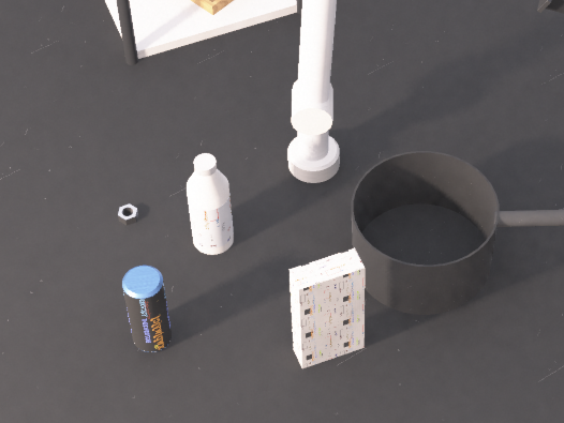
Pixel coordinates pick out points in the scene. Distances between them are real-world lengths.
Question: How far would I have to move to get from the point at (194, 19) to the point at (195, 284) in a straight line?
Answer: 0.5m

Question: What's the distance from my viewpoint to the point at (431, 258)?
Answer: 2.2m

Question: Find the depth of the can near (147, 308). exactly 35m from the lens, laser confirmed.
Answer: 35m can't be right. It looks like about 2m.

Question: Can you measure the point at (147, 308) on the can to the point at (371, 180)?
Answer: 0.4m

